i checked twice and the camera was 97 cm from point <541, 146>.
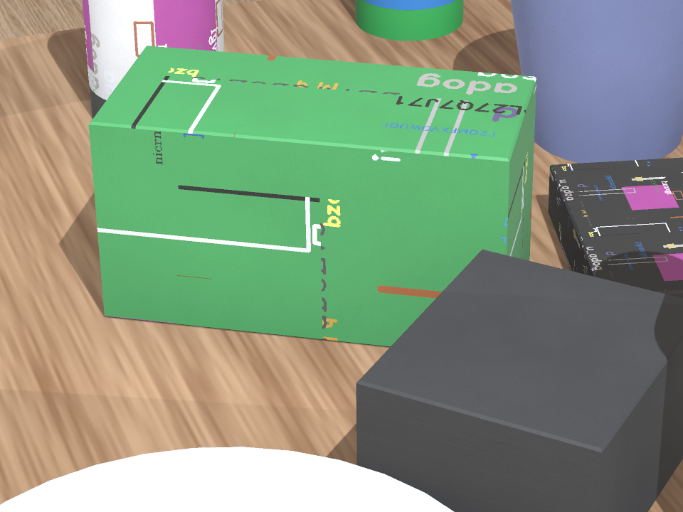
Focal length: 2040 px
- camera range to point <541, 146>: 97 cm
